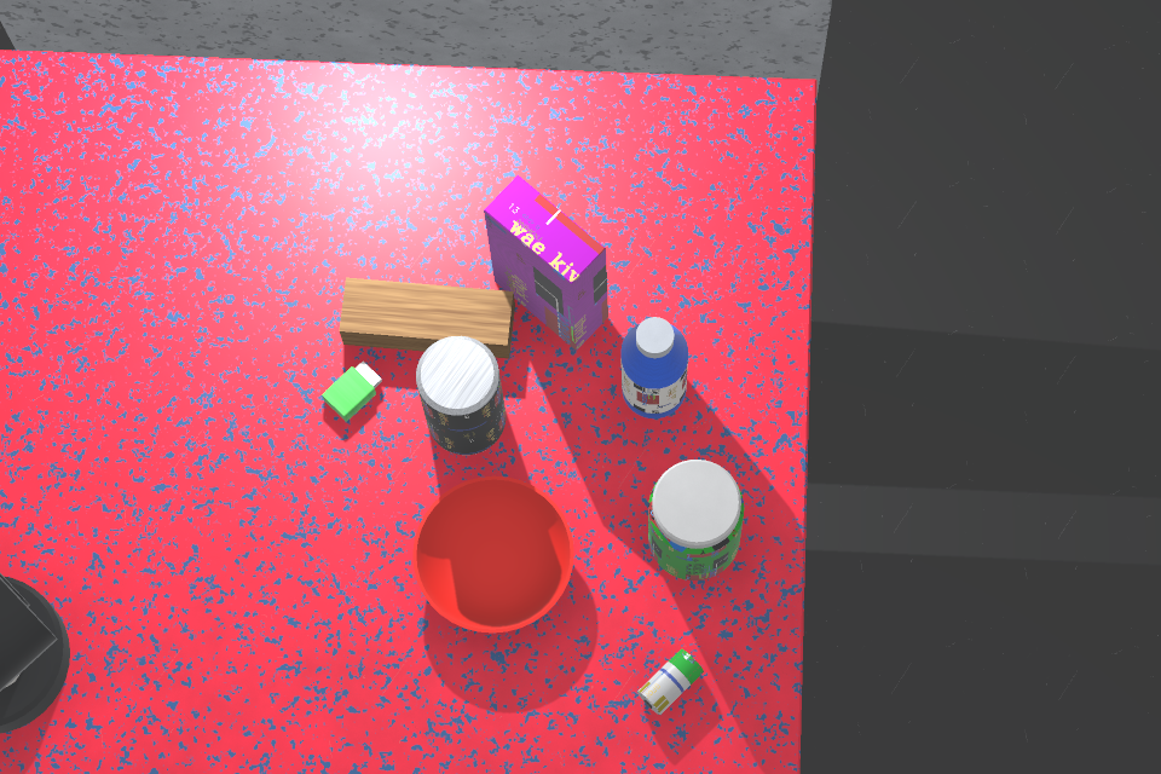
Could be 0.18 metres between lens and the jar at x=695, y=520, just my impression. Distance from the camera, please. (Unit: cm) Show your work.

Actual size ≈ 7.3 cm
Opposite edges: (648, 520), (741, 520)
Size in pixels = 741 - 648 = 93 px
Focal length ≈ 2640 px
Depth = focal length · actual size / size in pixels = 2640 · 7.3 / 93 = 207.2 cm
